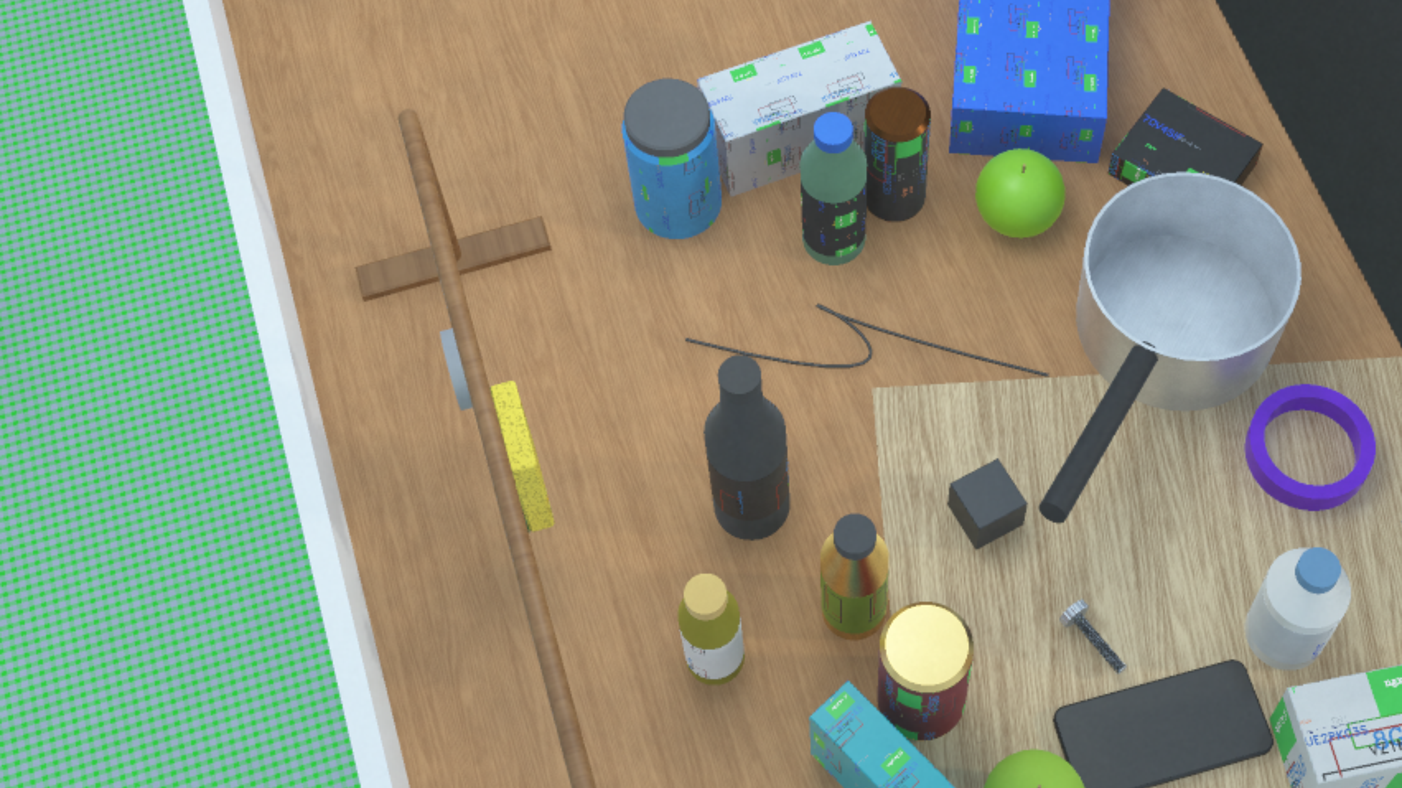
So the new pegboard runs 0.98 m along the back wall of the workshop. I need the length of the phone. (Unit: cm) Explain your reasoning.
Distance from the camera ~ 154.2 cm
Endpoints: (1065, 758), (1259, 703)
Size in pixels = sqrt((1259 - 1065)**2 + (758 - 703)**2) = 202 px
Focal length ~ 2090 px
Actual size = distance from the camera * size in pixels / focal length = 154.2 * 202 / 2090 = 14.9 cm
